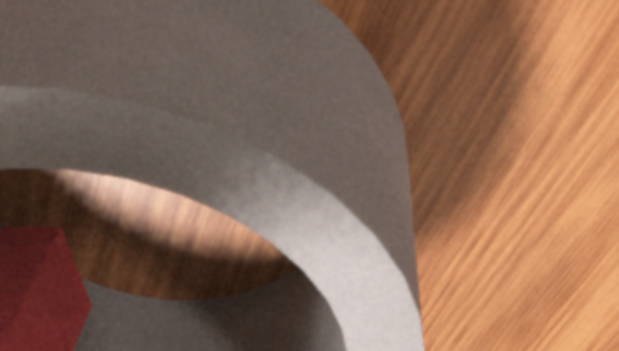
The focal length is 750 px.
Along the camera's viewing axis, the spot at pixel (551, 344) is 183 millimeters out.
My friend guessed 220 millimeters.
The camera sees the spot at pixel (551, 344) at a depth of 183 millimeters.
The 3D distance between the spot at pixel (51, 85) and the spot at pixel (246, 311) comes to 94 millimeters.
